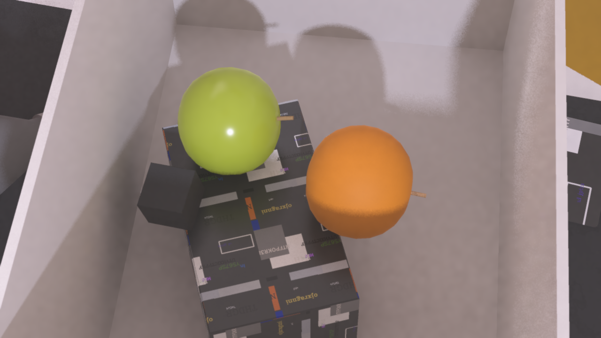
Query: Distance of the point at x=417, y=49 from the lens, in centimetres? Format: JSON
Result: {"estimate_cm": 87.1}
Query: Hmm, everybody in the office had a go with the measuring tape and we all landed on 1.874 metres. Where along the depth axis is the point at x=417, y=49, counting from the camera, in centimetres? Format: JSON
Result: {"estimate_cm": 187.4}
